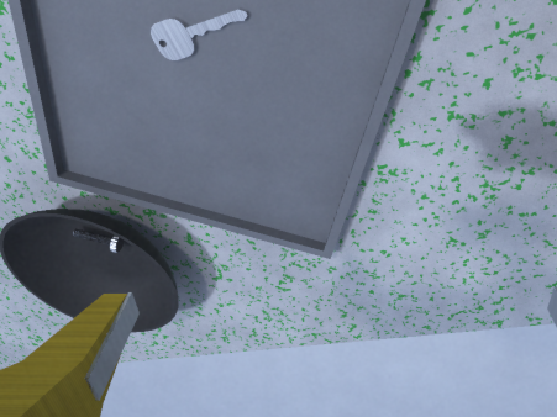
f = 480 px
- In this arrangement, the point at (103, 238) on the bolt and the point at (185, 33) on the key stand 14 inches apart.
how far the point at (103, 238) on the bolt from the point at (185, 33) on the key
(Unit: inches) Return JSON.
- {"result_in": 14}
